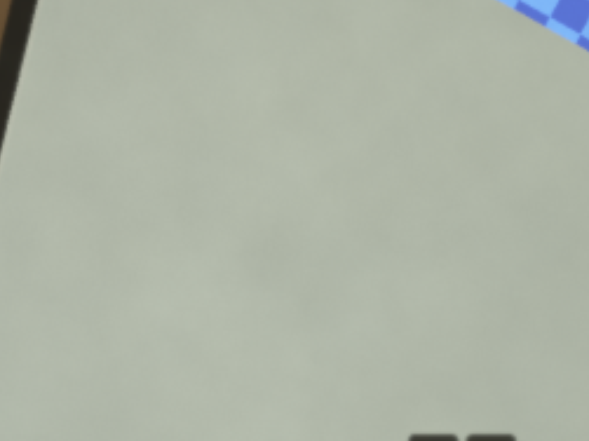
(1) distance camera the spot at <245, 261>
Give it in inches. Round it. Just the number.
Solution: 13
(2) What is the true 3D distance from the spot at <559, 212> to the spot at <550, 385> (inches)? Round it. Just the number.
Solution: 2
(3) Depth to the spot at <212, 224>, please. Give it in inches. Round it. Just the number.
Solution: 13
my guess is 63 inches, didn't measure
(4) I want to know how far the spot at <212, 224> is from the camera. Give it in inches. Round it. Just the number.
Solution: 13
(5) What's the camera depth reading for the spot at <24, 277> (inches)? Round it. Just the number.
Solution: 13
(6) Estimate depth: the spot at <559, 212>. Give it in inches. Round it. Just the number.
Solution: 13
